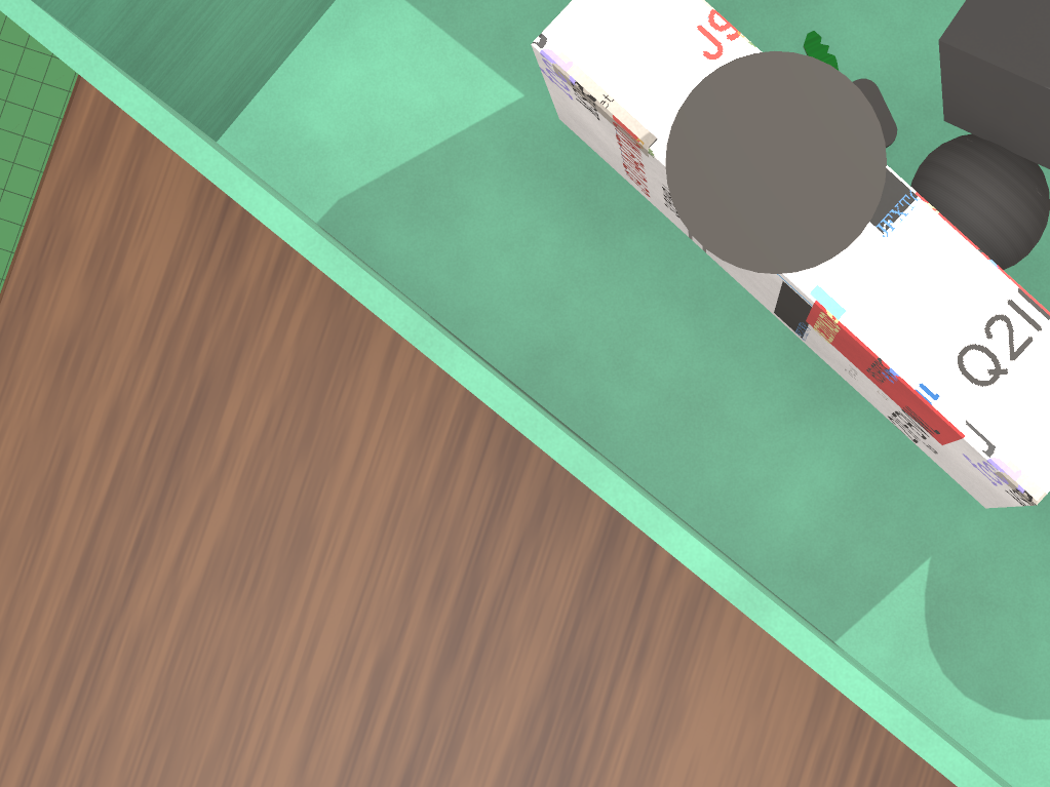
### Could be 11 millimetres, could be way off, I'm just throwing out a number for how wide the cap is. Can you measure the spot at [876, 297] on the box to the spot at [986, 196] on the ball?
The segment joining the spot at [876, 297] on the box and the spot at [986, 196] on the ball has a length of 72 millimetres.

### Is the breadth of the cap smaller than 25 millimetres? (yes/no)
no

